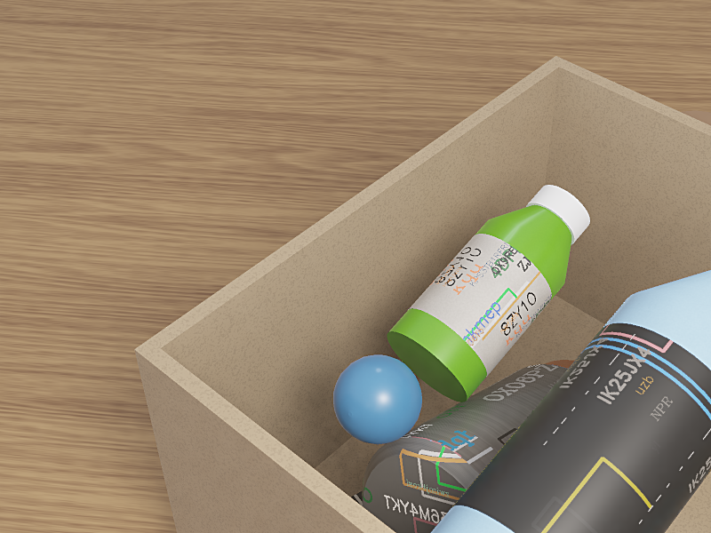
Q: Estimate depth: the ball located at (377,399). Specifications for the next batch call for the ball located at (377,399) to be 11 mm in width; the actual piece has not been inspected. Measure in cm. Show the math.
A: True size ≈ 3.8 cm
Opposite edges: (346, 368), (408, 430)
Size in the image = √((408 - 346)² + (430 - 368)²) = 88 px
Focal length ≈ 1130 px
Distance from the camera = focal length · true size / size in the image = 1130 · 3.8 / 88 = 48.8 cm
